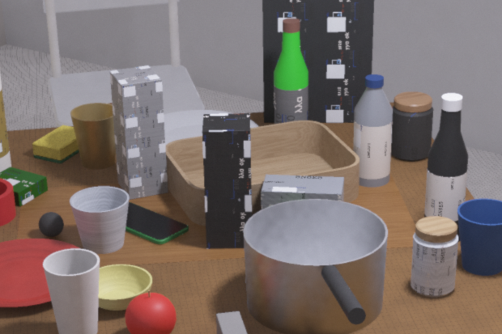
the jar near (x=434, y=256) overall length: 0.12 metres
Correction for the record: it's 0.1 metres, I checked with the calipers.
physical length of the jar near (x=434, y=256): 0.1 metres
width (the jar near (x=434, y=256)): 0.05 metres
